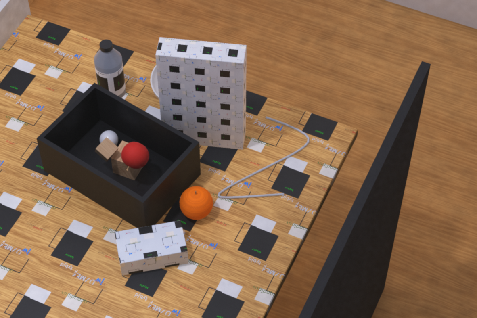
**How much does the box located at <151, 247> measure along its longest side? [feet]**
0.5 feet

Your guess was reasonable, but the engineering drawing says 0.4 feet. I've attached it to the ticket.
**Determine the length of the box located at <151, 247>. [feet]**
0.4 feet

